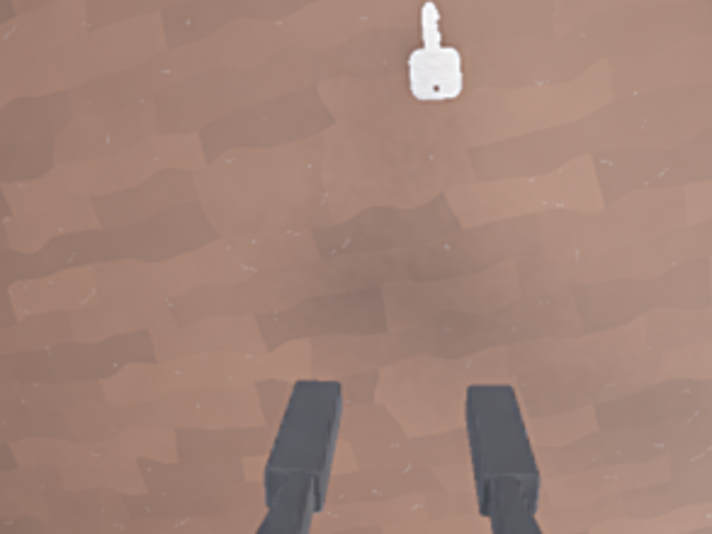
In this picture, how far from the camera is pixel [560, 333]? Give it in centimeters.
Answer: 41.2 cm.
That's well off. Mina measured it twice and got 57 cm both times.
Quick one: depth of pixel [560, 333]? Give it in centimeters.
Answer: 57 cm.
